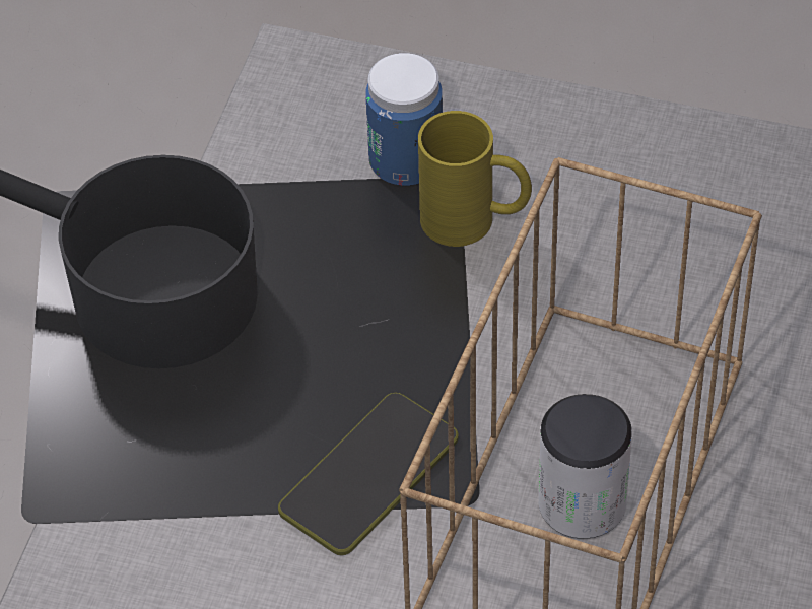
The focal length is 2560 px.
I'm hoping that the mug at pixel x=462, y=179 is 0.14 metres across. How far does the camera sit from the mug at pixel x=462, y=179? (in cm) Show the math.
True span: about 9.8 cm
Endpoints: (420, 179), (529, 176)
Span in the image = sqrt((529 - 420)^2 + (179 - 176)^2) = 109 px
Depth = focal length * true span / span in the image = 2560 * 9.8 / 109 = 230.2 cm
